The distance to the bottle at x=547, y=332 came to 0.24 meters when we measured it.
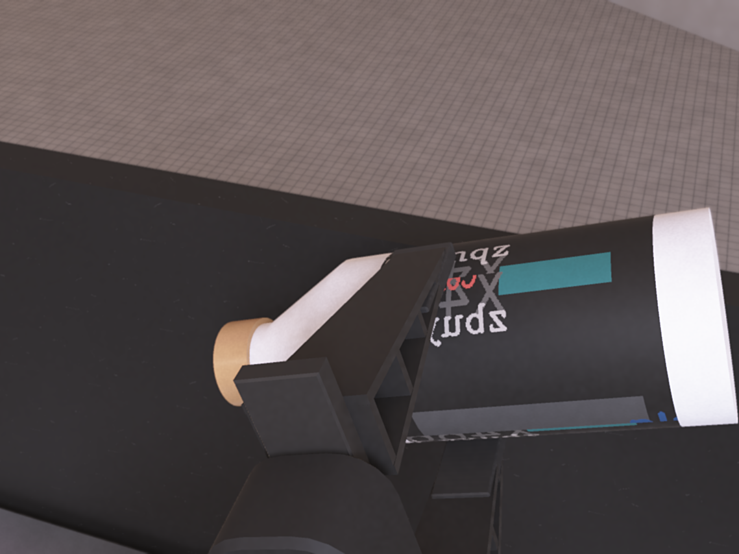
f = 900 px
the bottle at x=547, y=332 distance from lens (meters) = 0.24
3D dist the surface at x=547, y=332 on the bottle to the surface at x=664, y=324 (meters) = 0.03
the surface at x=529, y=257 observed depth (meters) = 0.251
